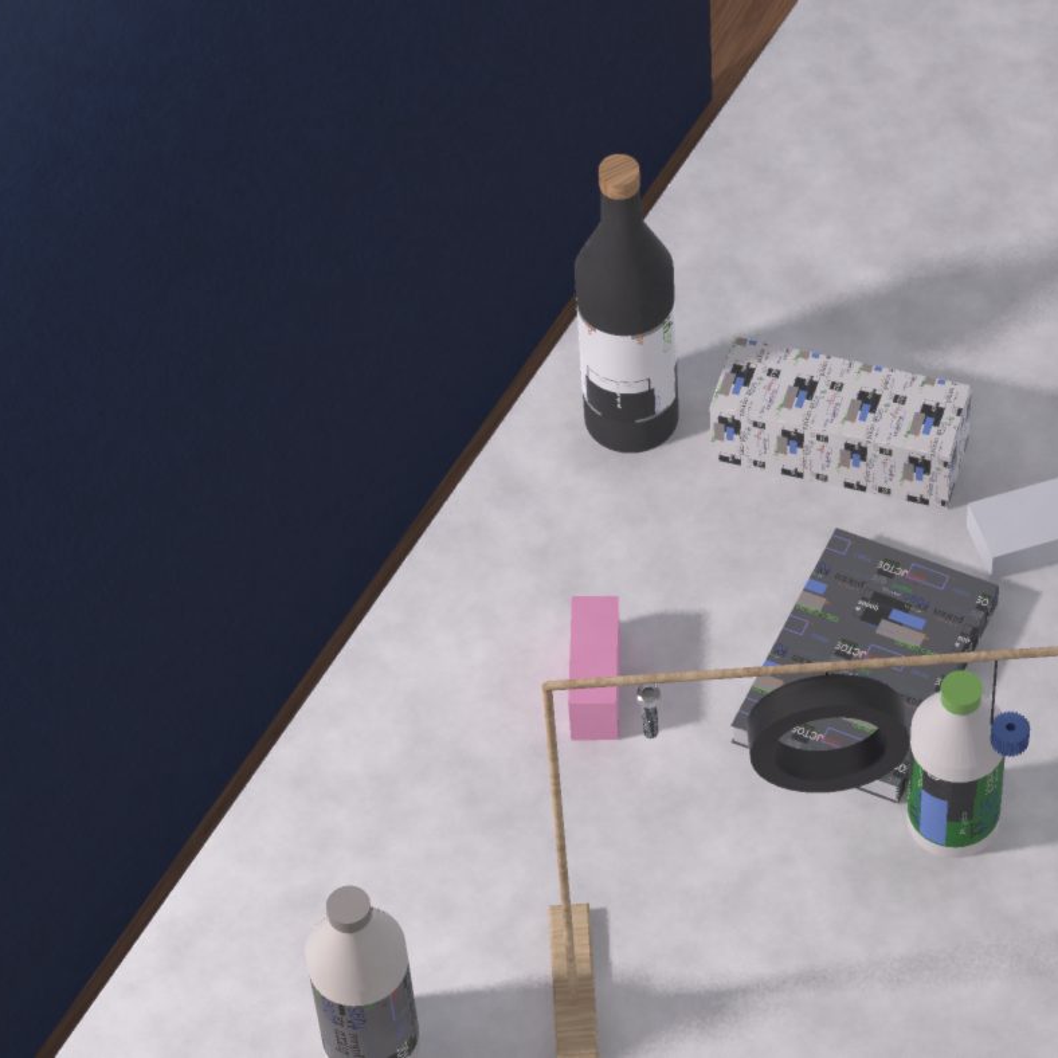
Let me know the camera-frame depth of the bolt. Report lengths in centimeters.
258 cm
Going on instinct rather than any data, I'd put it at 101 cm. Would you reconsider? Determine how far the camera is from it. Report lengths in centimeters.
258 cm
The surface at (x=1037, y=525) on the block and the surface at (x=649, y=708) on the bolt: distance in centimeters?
63 cm
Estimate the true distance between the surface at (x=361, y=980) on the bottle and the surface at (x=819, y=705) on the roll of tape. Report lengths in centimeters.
41 cm
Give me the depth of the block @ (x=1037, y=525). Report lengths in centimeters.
314 cm
